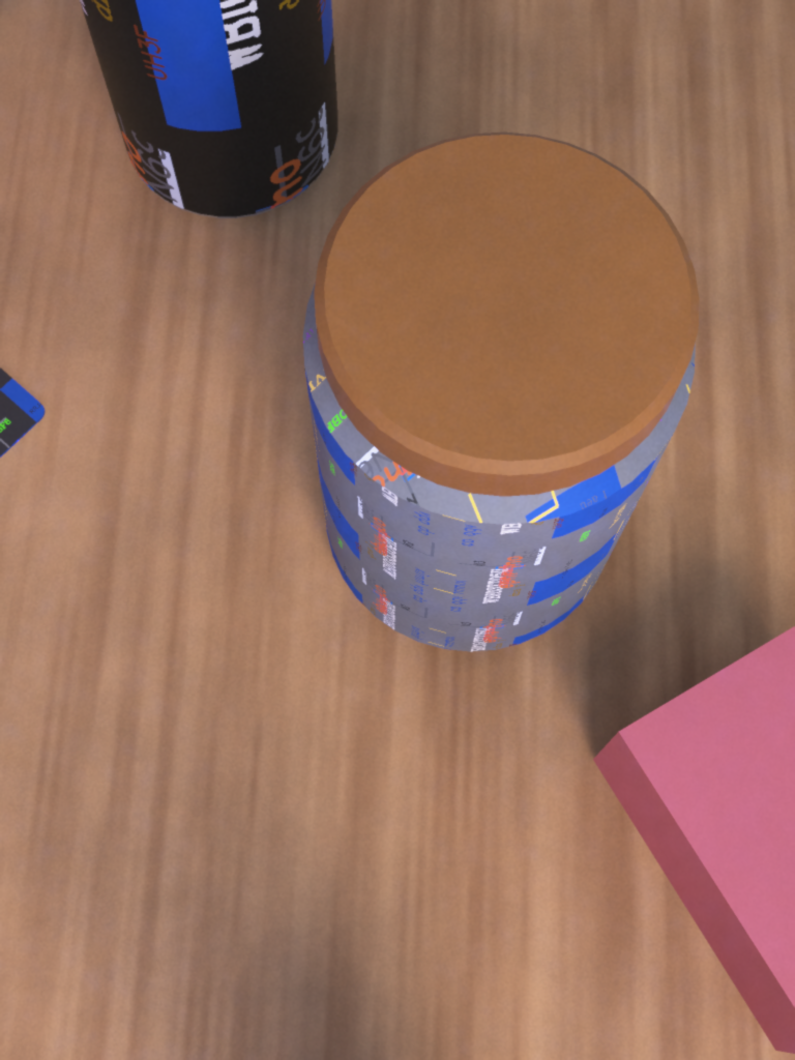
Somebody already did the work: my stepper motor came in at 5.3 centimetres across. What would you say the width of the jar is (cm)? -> 7.6 centimetres.
